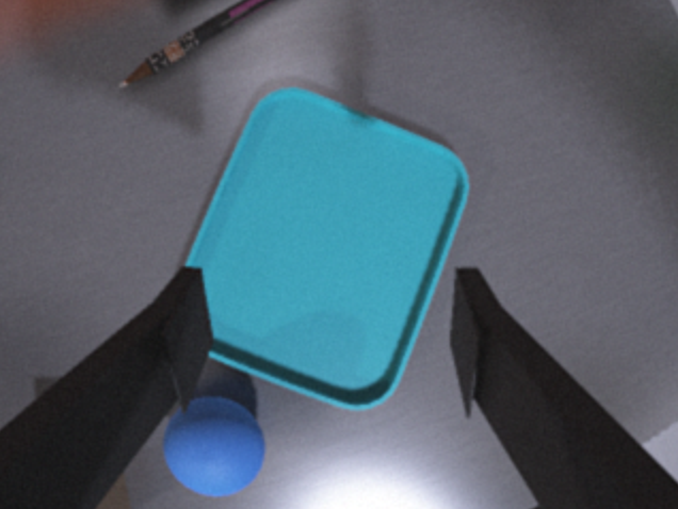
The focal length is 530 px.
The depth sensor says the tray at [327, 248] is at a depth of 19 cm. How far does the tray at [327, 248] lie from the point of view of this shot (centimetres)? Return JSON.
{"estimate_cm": 19}

